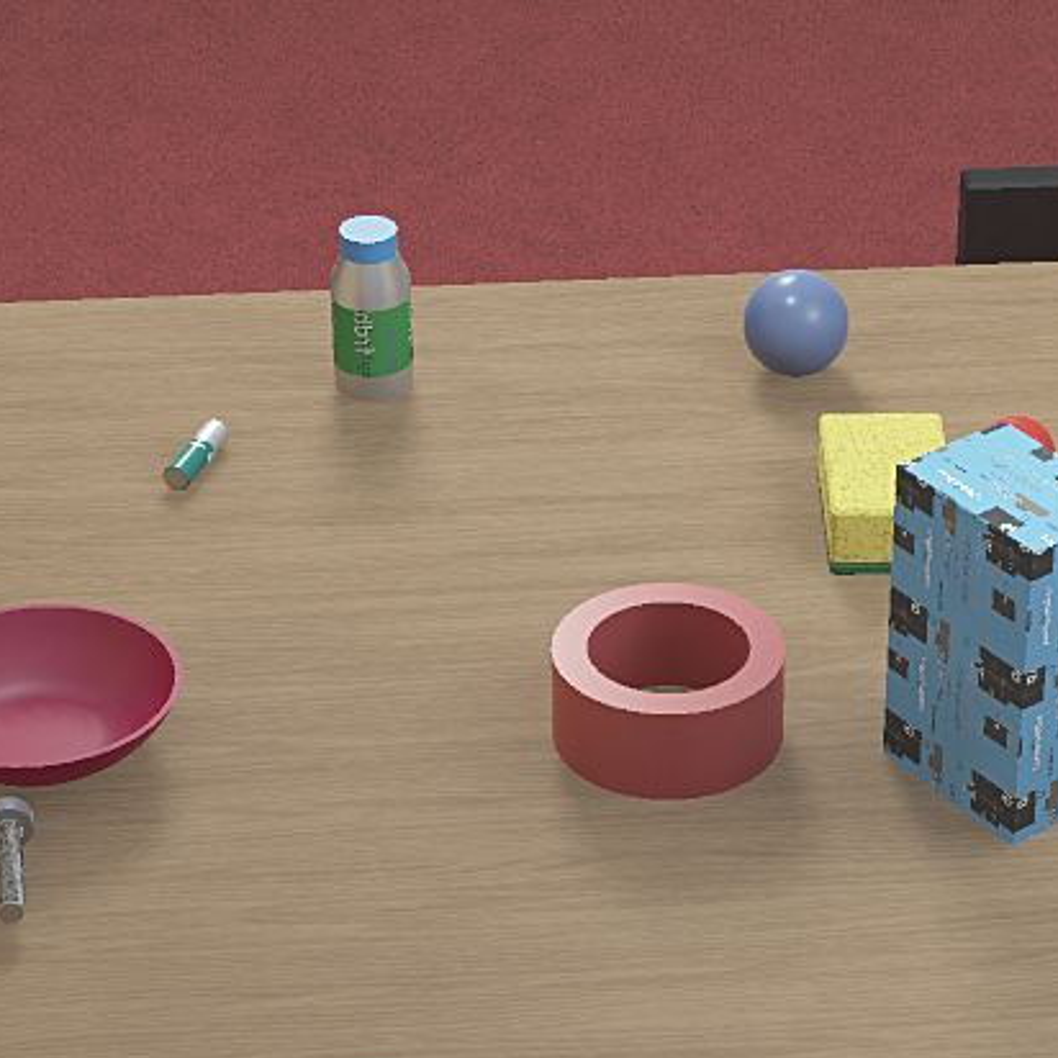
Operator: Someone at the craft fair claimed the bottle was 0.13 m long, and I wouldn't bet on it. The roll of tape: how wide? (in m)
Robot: 0.1 m
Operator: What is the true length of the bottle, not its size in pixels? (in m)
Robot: 0.1 m
